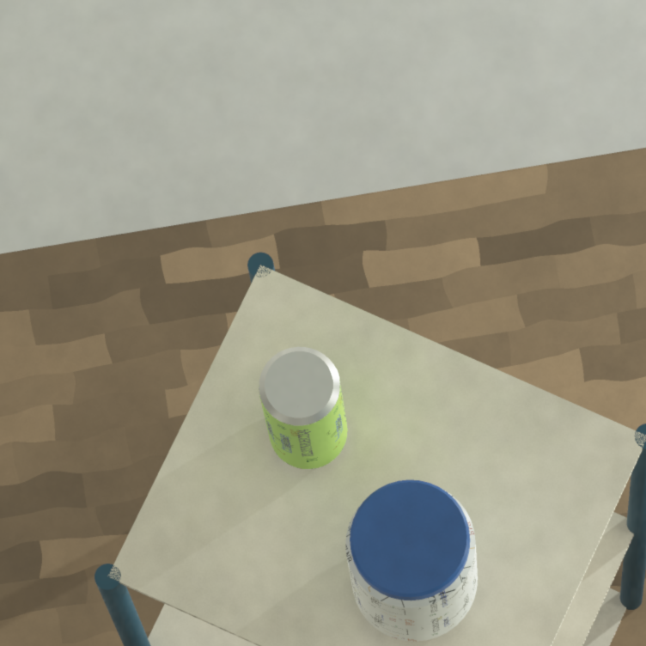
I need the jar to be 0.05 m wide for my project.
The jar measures 0.08 m across.
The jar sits 3.01 m from the camera.
